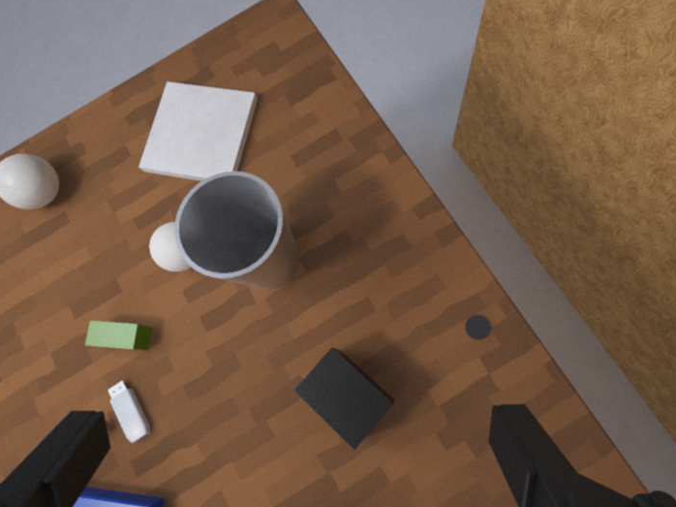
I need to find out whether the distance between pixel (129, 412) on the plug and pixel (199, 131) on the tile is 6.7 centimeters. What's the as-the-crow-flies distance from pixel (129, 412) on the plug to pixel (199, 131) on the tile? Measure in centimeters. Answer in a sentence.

The direct distance between pixel (129, 412) on the plug and pixel (199, 131) on the tile works out to 25.6 centimeters.

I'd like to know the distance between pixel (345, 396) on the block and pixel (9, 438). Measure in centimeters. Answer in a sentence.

As the crow flies, pixel (345, 396) on the block to pixel (9, 438) is 30.4 centimeters.

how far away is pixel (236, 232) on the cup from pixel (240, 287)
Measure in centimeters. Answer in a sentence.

From pixel (236, 232) on the cup to pixel (240, 287) it is 5.3 centimeters.

